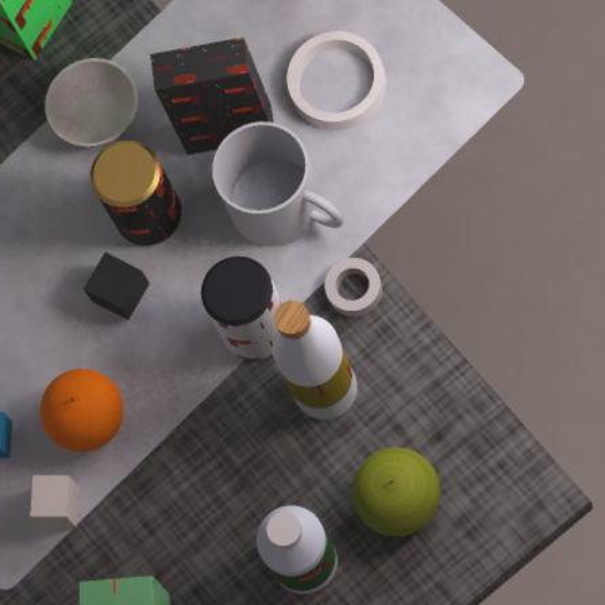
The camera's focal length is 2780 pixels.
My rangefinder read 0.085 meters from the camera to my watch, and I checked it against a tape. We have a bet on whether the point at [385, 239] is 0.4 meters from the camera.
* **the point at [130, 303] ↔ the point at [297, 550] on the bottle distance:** 0.3 meters
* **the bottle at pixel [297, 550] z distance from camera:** 2.4 meters
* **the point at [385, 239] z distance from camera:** 3.6 meters
